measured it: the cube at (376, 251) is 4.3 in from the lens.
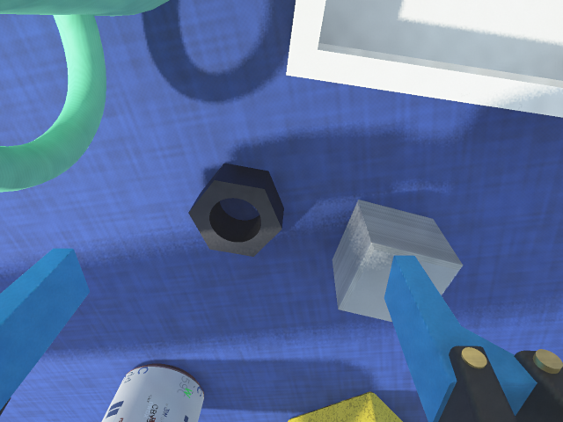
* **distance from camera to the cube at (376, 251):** 4.3 in
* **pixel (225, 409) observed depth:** 8.9 in
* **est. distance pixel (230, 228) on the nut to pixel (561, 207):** 5.4 in
